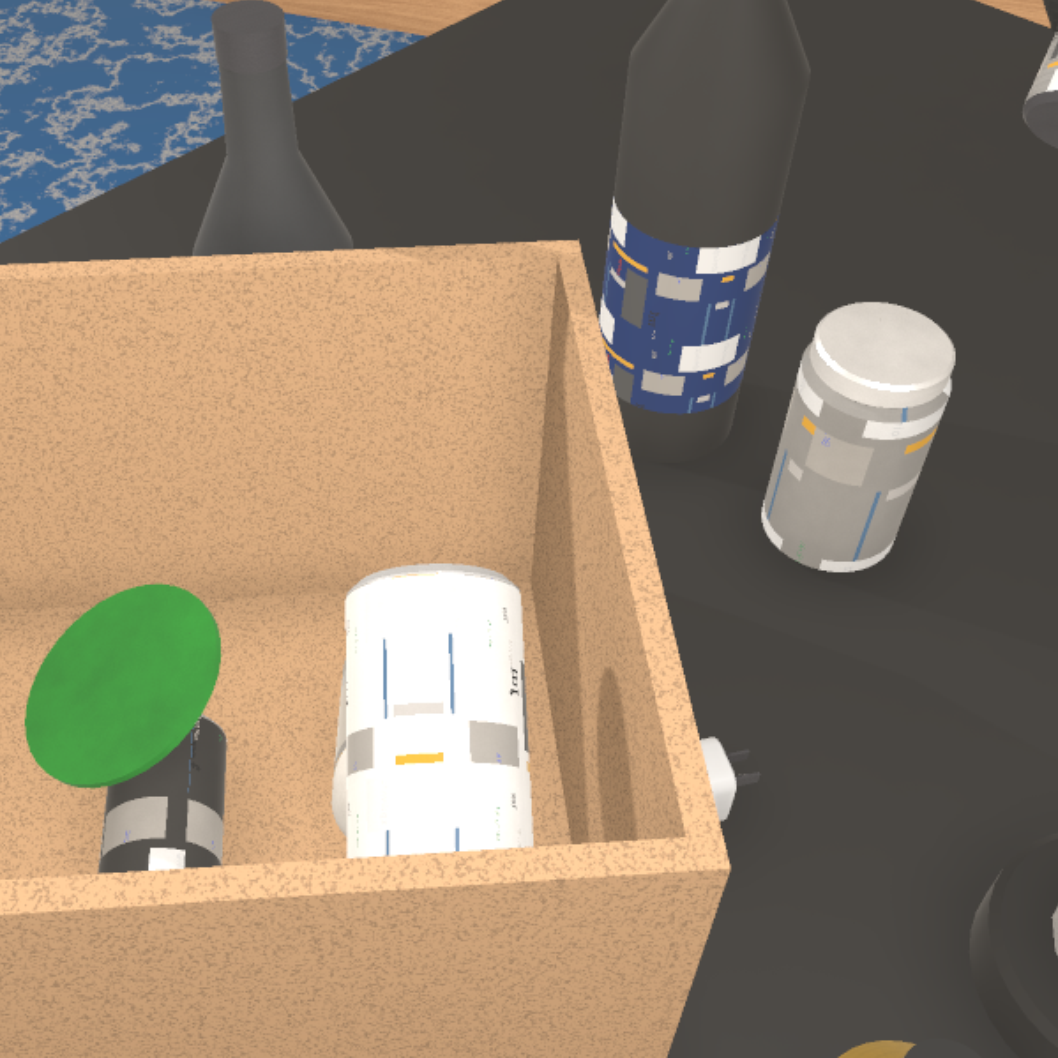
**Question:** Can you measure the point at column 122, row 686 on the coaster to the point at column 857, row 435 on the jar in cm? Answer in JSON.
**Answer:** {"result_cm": 37.6}

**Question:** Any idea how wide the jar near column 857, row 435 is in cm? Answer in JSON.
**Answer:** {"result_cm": 7.1}

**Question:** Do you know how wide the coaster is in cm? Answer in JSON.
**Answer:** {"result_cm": 10.4}

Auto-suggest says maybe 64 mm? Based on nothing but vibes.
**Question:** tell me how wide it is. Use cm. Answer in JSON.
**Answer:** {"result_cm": 10.4}

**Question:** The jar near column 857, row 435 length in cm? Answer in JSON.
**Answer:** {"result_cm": 14.6}

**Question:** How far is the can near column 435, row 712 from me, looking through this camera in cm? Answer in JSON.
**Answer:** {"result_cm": 45.3}

